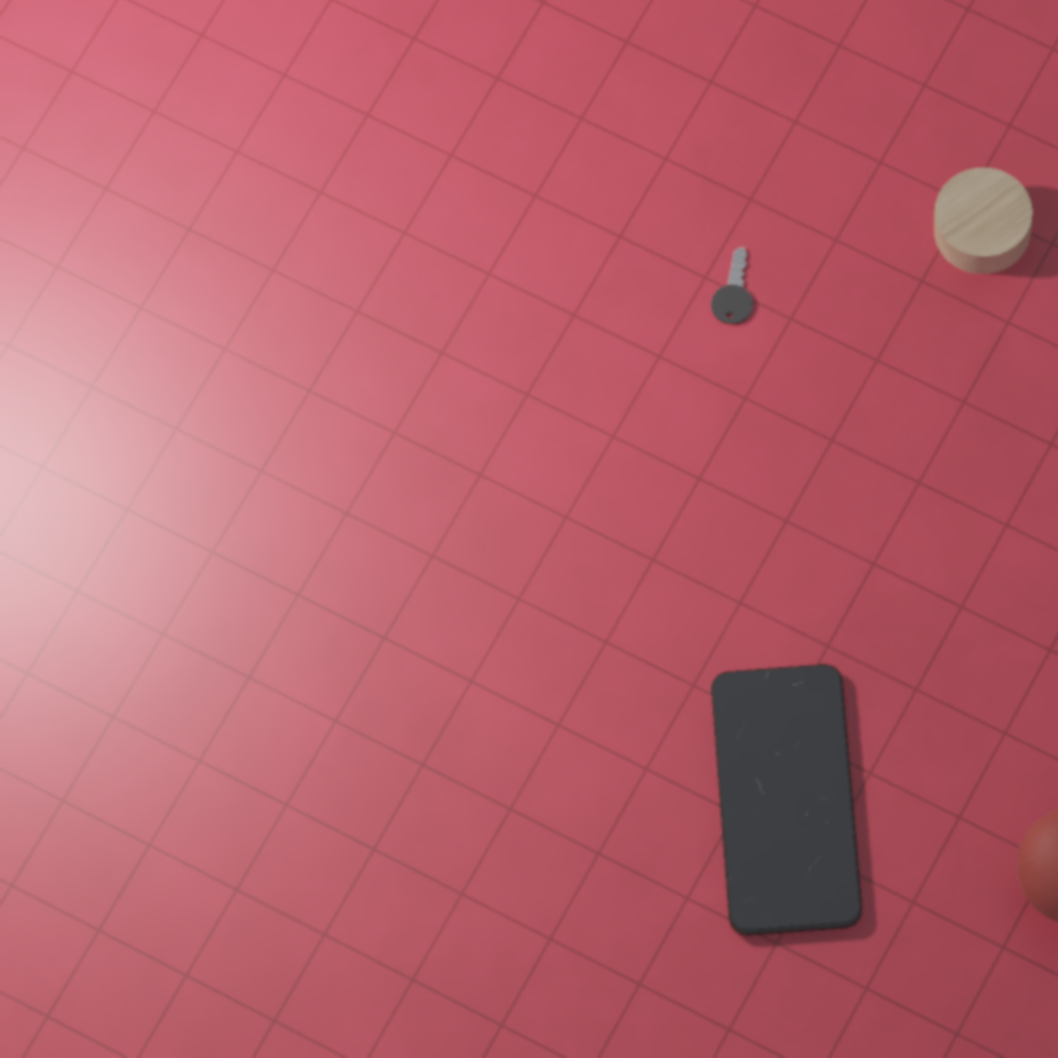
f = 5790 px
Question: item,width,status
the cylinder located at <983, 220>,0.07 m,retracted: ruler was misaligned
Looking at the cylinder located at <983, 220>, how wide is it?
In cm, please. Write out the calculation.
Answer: Distance: about 317.3 cm
Edge pixels: (934, 220), (1030, 220)
Apparent size = 1030 - 934 = 96 px
Real size = distance * apparent size / focal length = 317.3 * 96 / 5790 = 5.3 cm
